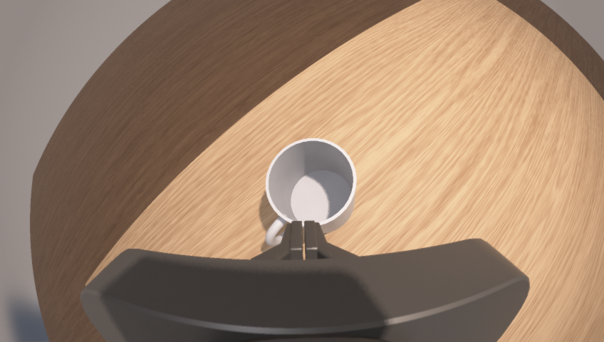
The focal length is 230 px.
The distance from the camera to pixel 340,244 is 27.9 cm.
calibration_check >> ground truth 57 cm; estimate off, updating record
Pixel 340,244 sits 57 cm from the camera.
